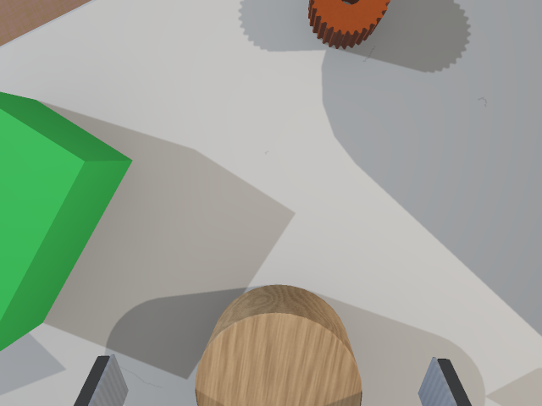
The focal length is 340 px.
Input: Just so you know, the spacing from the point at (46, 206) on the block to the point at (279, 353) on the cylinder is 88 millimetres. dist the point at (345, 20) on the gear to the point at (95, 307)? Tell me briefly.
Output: I get 146 millimetres.
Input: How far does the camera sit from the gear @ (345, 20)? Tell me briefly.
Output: 108 millimetres.
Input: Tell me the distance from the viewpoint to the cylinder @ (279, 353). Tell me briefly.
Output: 113 millimetres.
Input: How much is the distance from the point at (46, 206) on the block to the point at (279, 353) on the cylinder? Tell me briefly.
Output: I'll go with the given 88 millimetres.
